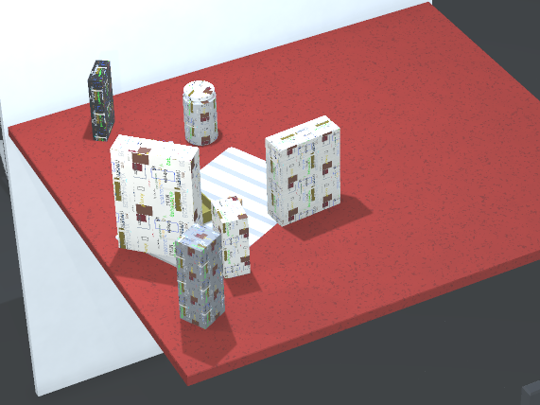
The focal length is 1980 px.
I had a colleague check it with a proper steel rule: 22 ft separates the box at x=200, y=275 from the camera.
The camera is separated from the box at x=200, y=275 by 22 ft.
